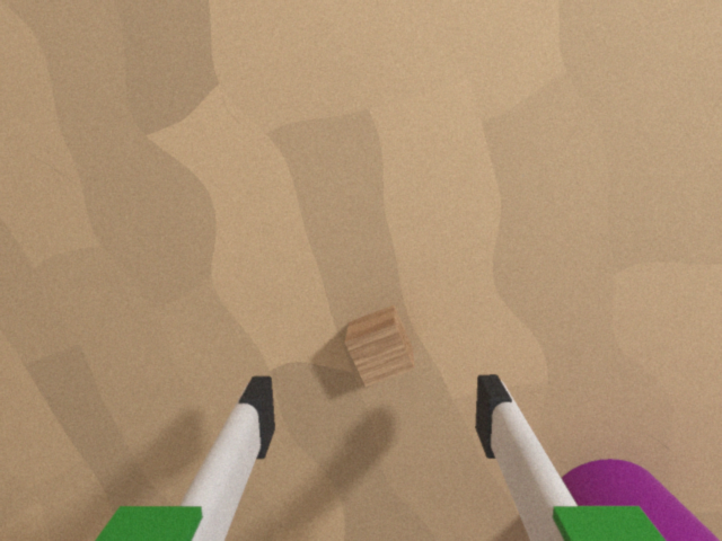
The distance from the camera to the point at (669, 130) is 0.186 m.
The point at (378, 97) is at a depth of 0.19 m.
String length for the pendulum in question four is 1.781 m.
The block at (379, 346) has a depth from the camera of 0.195 m.
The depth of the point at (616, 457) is 0.229 m.
